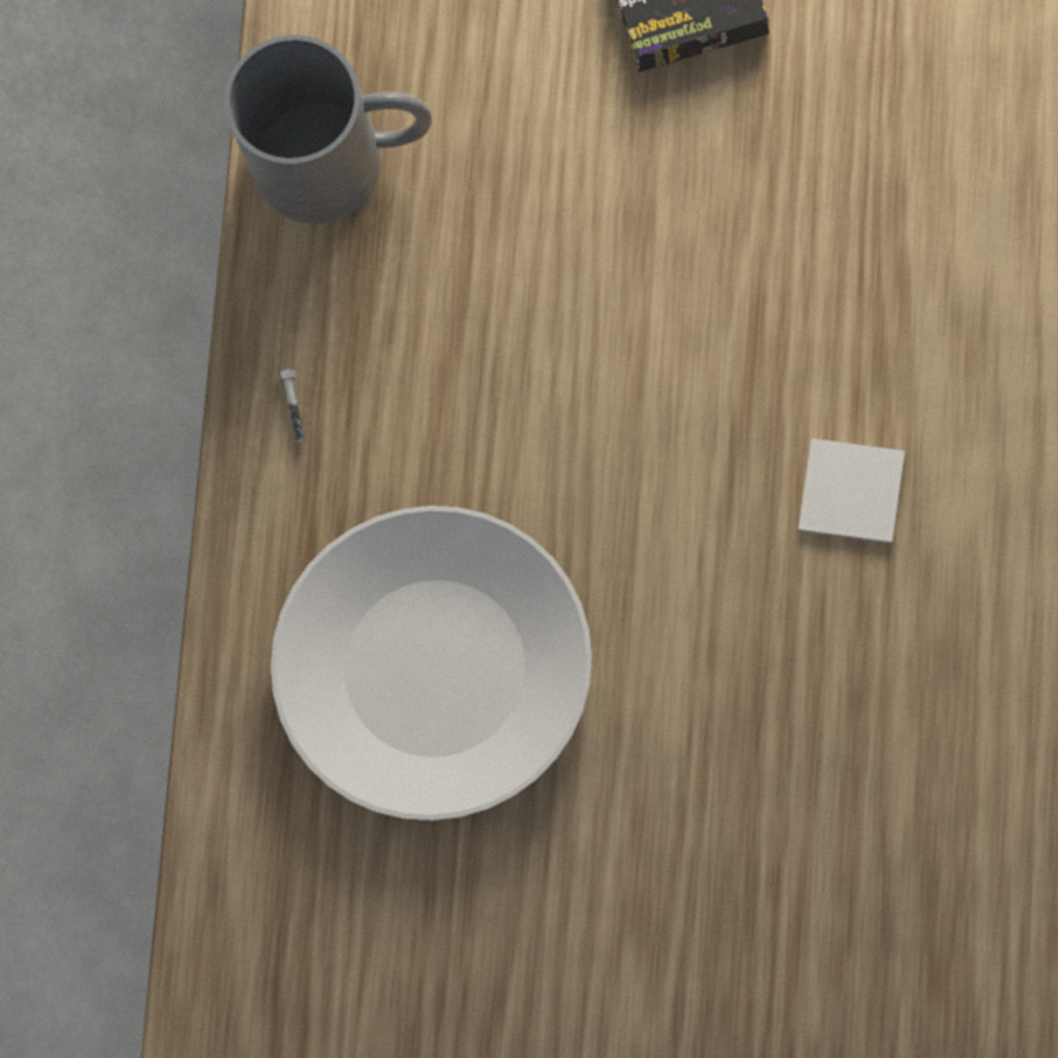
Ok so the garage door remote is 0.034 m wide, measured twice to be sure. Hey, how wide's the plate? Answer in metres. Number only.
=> 0.19
